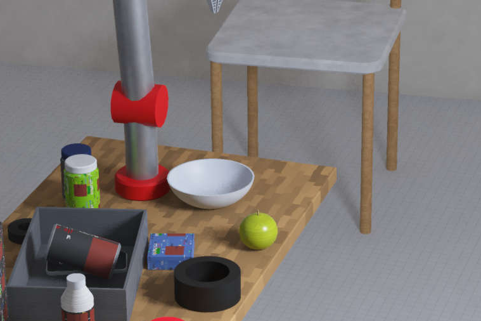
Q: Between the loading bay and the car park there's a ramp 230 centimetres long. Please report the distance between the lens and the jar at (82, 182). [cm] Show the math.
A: Actual span ≈ 6.2 cm
Opposite edges: (65, 182), (98, 180)
Apparent span = √((98 − 65)² + (182 − 180)²) = 33 px
Focal length ≈ 1960 px
Distance from the camera = focal length × actual span / apparent span = 1960 × 6.2 / 33 = 368.2 cm
